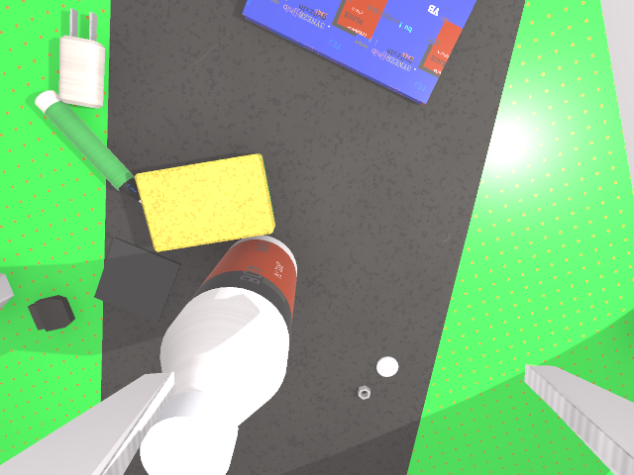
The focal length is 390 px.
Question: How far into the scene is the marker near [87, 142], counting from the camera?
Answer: 10.8 in

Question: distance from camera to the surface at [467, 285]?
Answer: 12.6 in

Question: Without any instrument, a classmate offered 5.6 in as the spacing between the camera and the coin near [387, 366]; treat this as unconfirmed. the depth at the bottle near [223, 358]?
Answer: 6.1 in

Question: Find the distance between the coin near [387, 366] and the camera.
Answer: 13.1 in

